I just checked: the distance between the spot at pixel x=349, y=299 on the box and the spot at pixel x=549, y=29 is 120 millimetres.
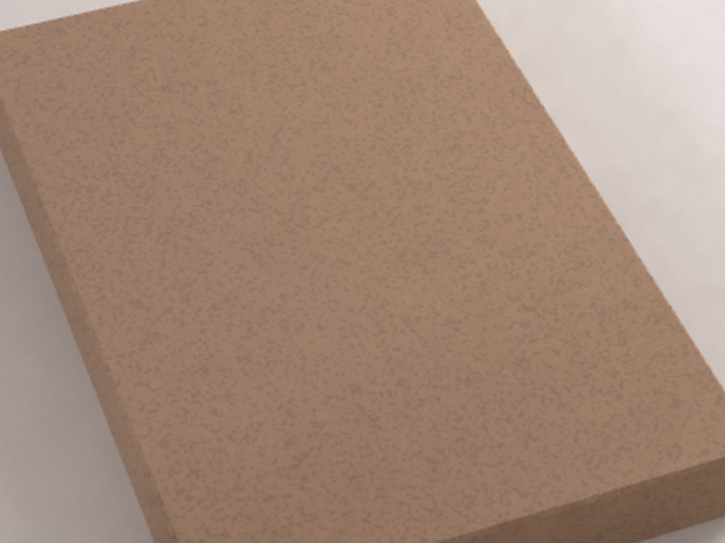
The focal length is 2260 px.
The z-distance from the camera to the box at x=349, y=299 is 461 millimetres.
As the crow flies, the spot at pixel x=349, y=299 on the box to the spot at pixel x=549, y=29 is 120 millimetres.
